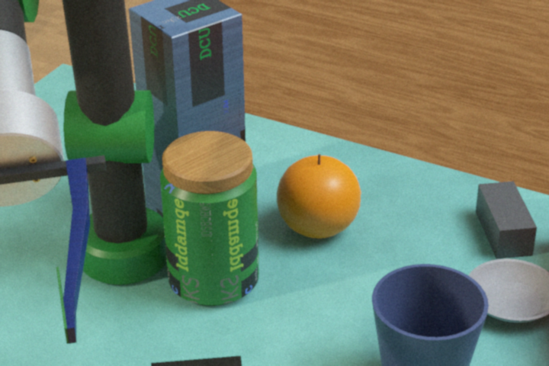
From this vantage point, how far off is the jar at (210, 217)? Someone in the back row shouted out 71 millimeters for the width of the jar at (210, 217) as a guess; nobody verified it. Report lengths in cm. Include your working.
True span ≈ 7.4 cm
Opposite edges: (163, 220), (256, 216)
Span in pixels = √((256 − 163)² + (220 − 216)²) = 93 px
Focal length ≈ 1170 px
Depth = focal length × true span / span in pixels = 1170 × 7.4 / 93 = 93.1 cm
